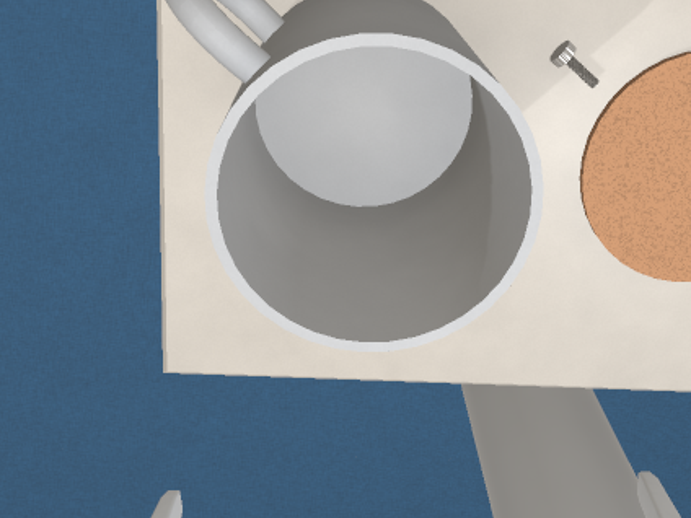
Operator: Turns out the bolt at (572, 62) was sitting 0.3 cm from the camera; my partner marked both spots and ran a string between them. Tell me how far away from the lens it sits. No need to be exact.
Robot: About 0.3 meters, going by the photo. Is 0.3 cm a typo?
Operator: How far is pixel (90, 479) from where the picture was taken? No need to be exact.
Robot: Close to 1.53 meters.
